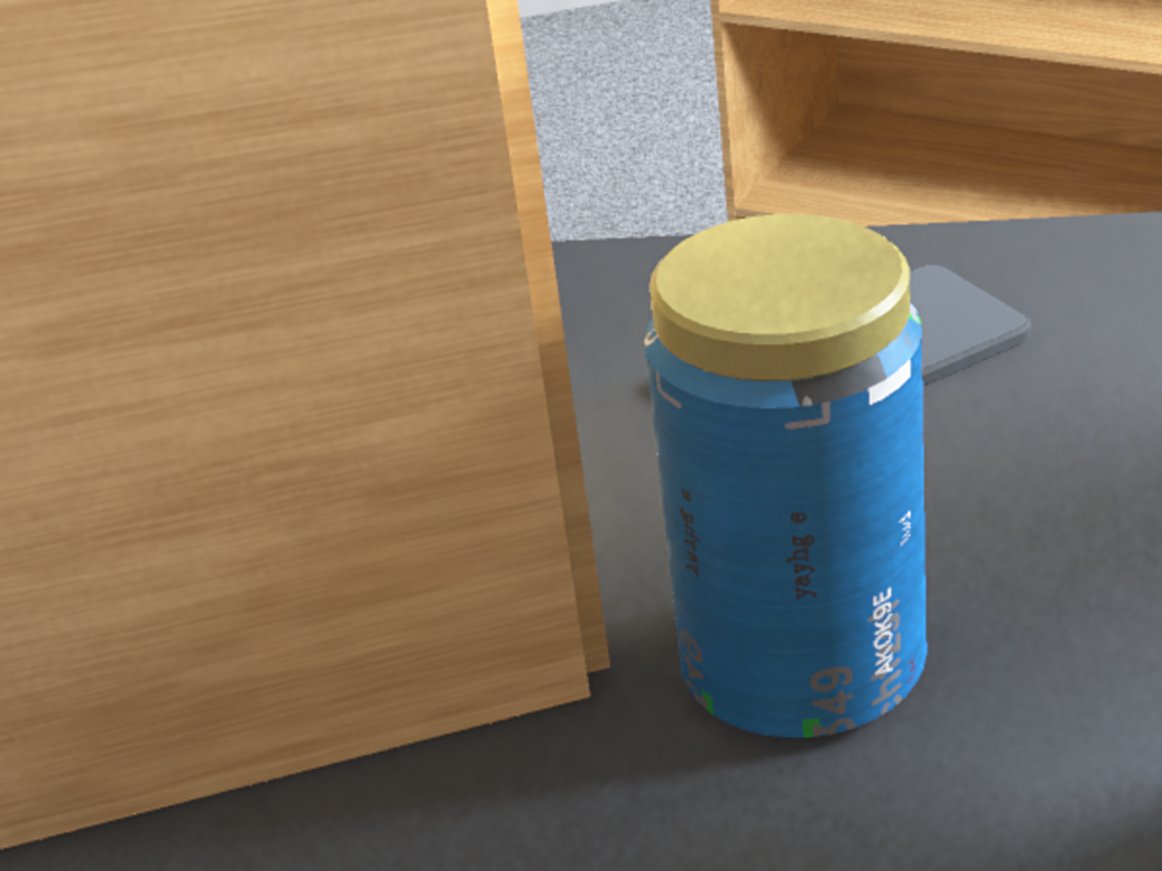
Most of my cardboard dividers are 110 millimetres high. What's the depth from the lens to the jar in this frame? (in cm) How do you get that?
Actual size ~ 7.5 cm
Edge pixels: (662, 478), (923, 472)
Size in the image = sqrt((923 - 662)**2 + (478 - 472)**2) = 261 px
Focal length ~ 1720 px
Distance from the camera = focal length * actual size / size in the image = 1720 * 7.5 / 261 = 49.4 cm
